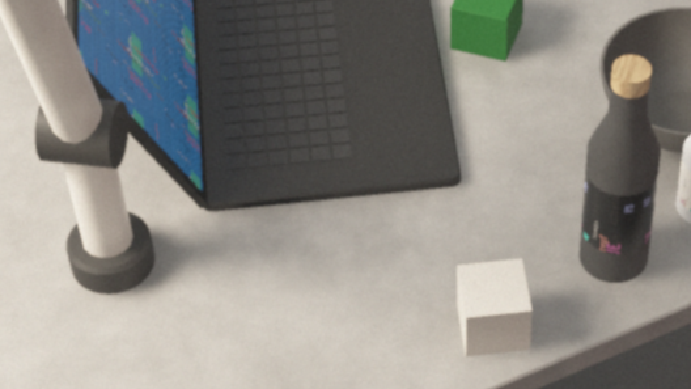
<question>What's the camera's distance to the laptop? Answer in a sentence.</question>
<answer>I'd estimate 5.6 ft.</answer>
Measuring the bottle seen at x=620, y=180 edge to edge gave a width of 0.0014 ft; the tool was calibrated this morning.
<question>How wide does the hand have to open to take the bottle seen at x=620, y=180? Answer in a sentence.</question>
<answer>About 0.2 ft, going by the photo. Is 0.0014 ft a typo?</answer>
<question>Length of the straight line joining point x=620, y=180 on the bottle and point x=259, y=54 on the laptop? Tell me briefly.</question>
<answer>~1.4 ft</answer>
